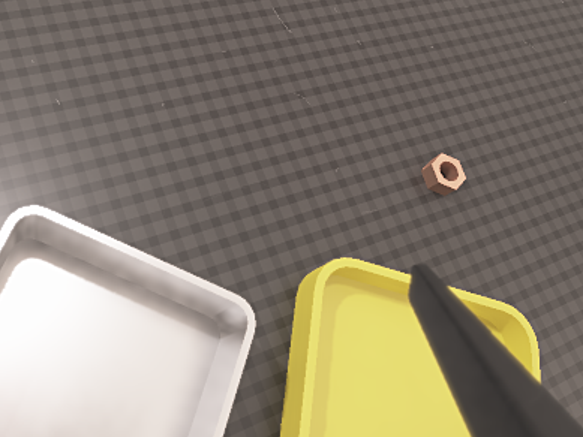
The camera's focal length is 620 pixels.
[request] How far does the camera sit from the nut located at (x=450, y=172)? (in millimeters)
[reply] 370
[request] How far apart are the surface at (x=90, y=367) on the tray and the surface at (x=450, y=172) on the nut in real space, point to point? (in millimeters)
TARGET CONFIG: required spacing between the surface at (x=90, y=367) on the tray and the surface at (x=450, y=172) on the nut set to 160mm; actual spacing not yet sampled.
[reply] 228
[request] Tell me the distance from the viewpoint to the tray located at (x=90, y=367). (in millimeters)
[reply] 252
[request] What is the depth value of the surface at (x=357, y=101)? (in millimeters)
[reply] 366
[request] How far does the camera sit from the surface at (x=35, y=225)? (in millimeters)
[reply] 240
